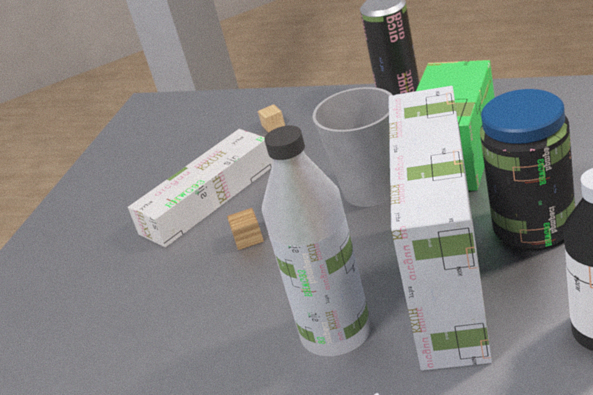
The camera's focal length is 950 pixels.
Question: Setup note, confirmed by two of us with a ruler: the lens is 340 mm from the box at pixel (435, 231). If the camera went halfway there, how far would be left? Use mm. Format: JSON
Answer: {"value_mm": 170}

